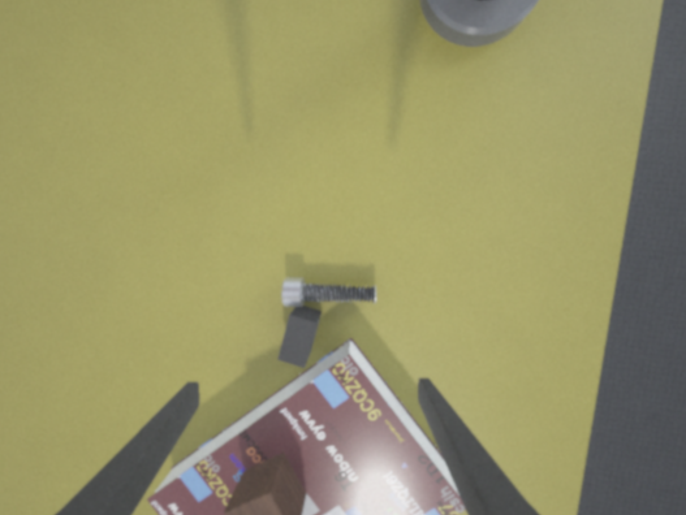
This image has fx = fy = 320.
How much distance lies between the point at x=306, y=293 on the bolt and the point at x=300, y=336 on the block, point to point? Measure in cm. 3.4
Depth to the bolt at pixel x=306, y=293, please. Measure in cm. 26.9
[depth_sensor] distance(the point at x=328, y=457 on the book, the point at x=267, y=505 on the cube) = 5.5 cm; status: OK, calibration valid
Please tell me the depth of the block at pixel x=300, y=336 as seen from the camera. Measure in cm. 25.9
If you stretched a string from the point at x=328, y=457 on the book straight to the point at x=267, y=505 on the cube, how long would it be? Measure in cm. 5.5
